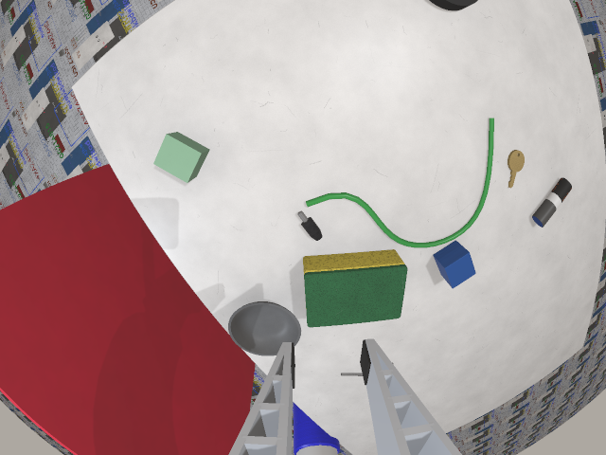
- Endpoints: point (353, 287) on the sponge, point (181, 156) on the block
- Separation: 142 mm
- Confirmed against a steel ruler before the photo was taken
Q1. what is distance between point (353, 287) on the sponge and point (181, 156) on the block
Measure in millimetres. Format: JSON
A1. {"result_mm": 142}

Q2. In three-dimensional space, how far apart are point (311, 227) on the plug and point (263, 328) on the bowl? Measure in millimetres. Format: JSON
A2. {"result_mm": 103}

